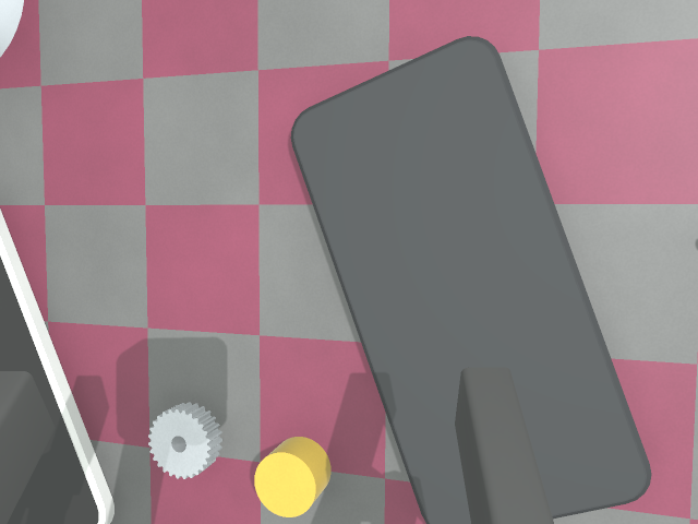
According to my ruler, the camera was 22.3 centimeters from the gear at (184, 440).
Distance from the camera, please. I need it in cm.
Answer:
22.3 centimeters
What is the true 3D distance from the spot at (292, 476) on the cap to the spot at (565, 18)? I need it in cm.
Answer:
16.2 centimeters
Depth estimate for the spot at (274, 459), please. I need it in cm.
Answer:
19.7 centimeters
